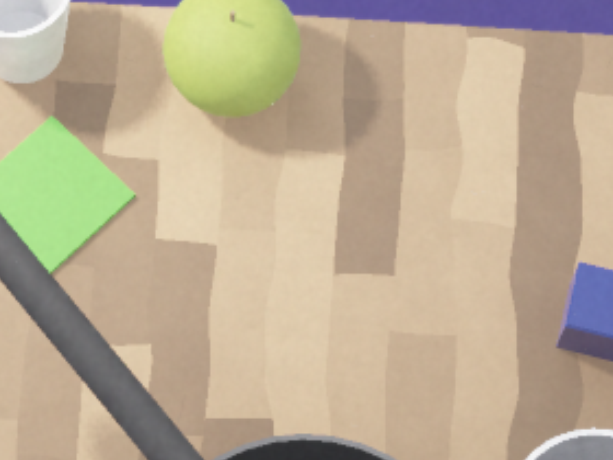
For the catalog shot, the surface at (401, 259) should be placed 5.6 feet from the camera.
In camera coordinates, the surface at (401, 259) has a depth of 4.2 feet.
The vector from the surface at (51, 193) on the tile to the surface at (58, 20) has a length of 0.3 feet.
